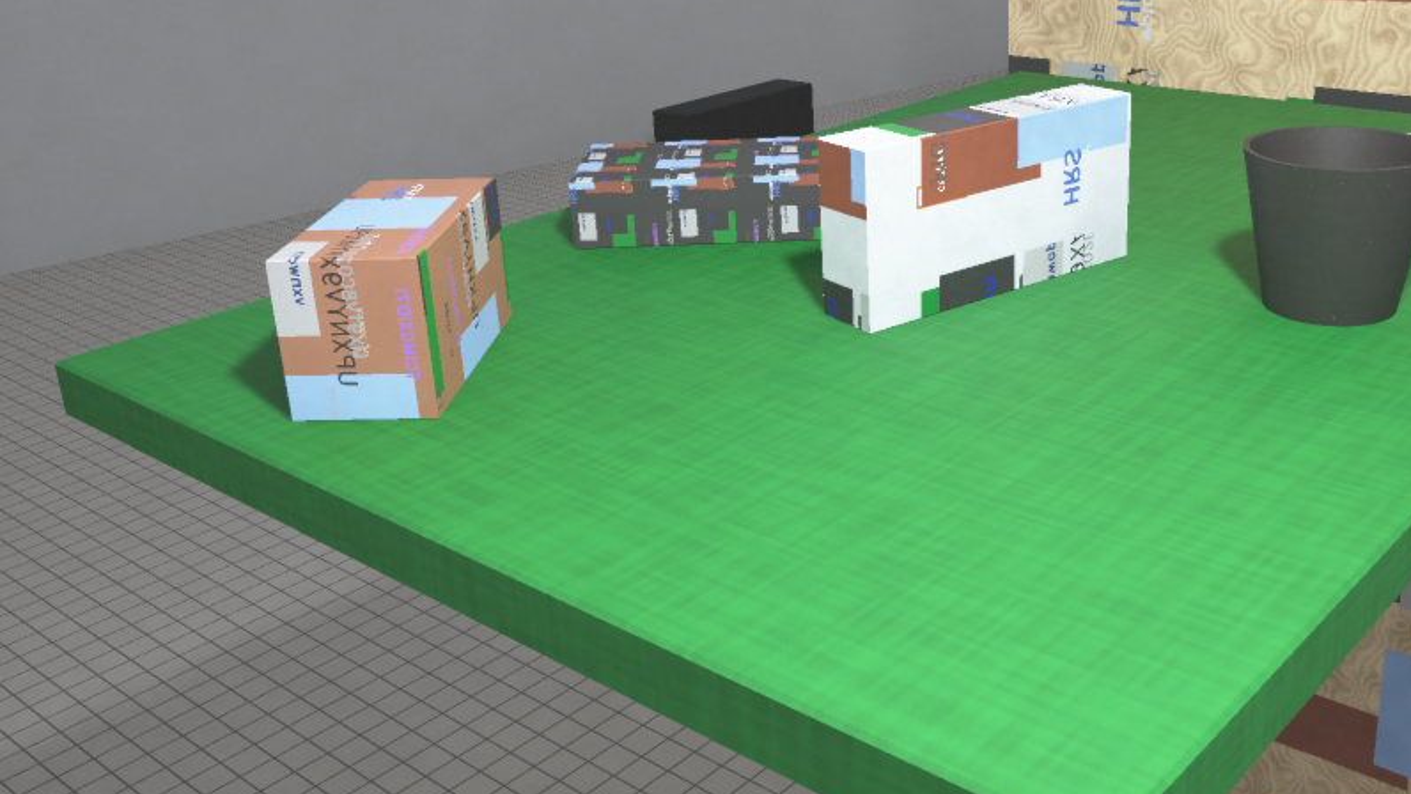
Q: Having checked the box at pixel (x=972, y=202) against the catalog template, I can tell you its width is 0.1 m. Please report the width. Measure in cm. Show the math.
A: Real size = 10.0 cm (given)
No estimate is needed, so the answer is 10.0 cm.
